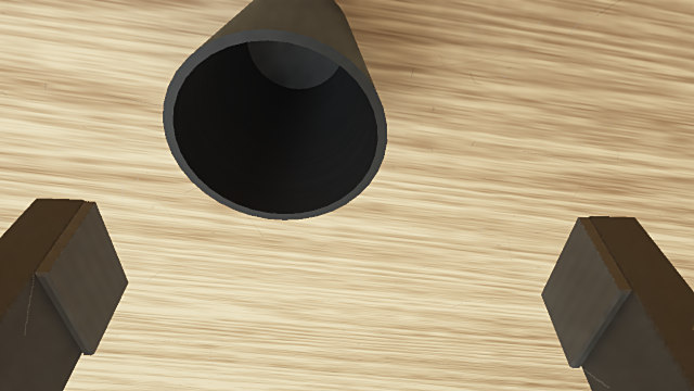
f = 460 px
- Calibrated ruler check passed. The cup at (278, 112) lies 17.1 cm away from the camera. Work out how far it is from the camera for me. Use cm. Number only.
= 17.1
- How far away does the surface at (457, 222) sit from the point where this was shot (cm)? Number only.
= 23.6
